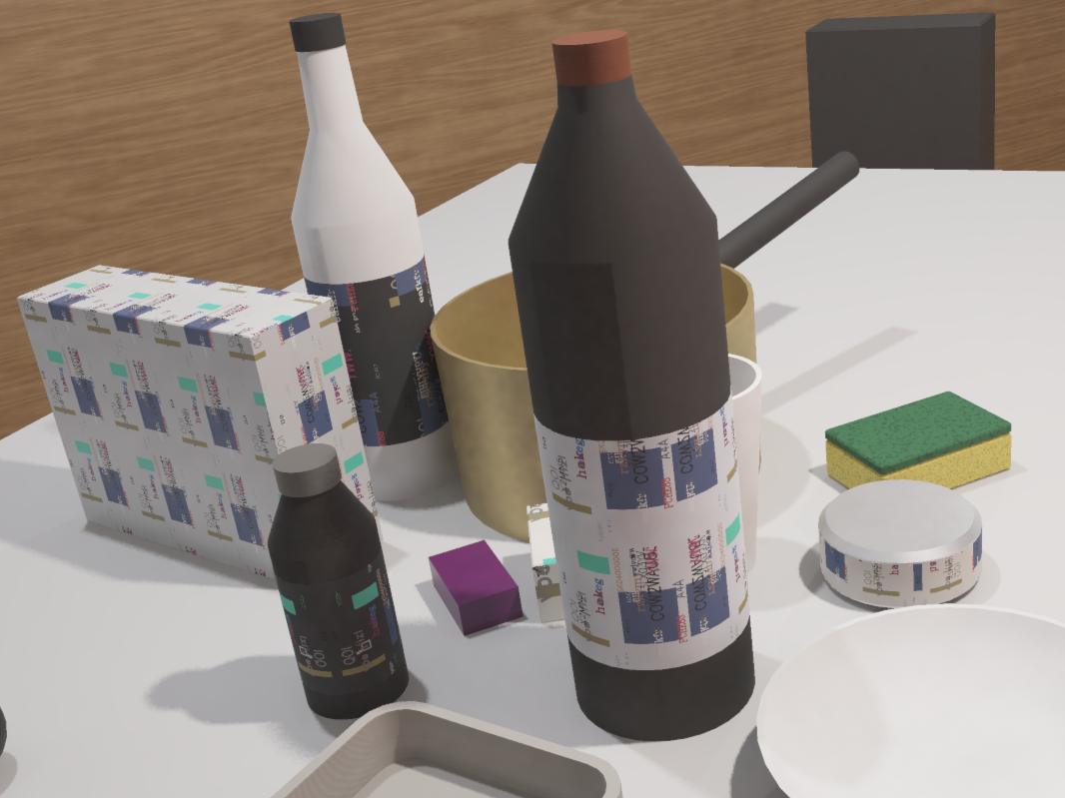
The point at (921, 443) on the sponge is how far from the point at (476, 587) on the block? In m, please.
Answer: 0.275 metres
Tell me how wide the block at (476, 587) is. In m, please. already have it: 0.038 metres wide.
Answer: 0.038 metres
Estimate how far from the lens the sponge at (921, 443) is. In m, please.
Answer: 0.775 metres
